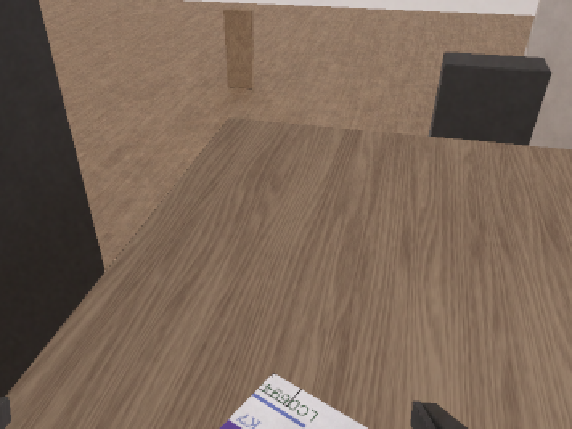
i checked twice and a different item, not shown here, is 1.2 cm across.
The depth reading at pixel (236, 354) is 40.6 cm.
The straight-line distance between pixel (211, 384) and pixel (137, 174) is 176.2 cm.
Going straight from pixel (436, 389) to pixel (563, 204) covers 32.5 cm.
